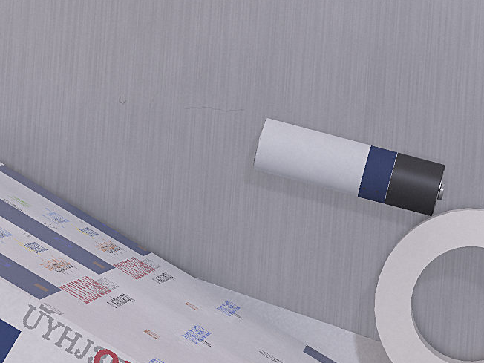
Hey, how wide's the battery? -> approx. 14 mm
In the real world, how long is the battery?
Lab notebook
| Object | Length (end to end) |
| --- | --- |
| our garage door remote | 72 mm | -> approx. 51 mm
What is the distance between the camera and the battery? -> approx. 756 mm
